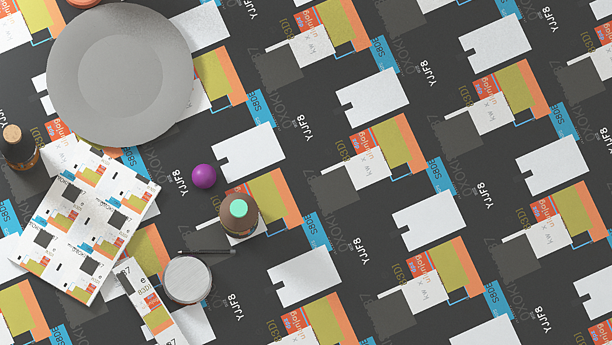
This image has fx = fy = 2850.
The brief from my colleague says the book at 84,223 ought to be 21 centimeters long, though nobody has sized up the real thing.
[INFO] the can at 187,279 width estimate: 8 centimeters
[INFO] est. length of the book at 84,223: 24 centimeters
